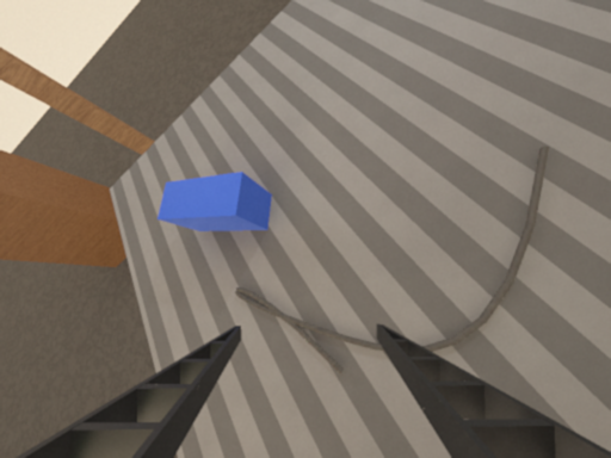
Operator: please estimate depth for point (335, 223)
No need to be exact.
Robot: 0.23 m
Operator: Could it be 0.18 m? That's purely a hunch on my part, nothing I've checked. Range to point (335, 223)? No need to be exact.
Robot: 0.23 m
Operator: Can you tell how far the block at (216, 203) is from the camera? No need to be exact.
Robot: 0.22 m
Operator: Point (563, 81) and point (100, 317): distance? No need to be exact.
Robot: 2.36 m
